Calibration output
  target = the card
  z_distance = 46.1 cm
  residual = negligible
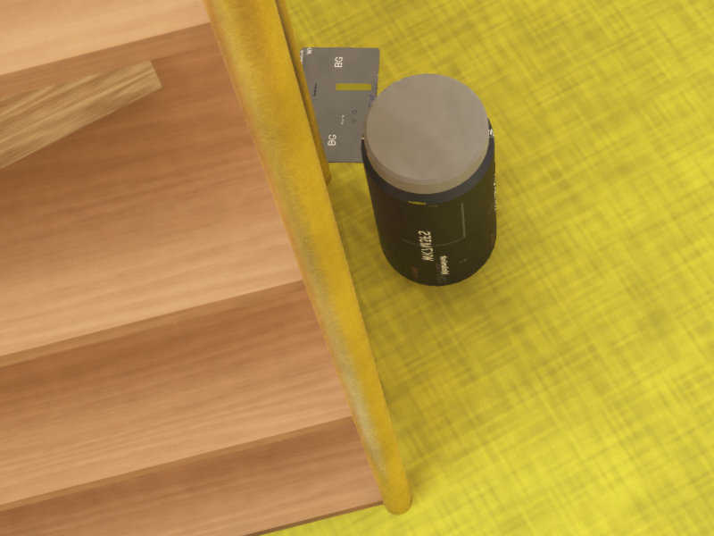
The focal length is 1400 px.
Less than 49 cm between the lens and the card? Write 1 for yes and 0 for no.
1

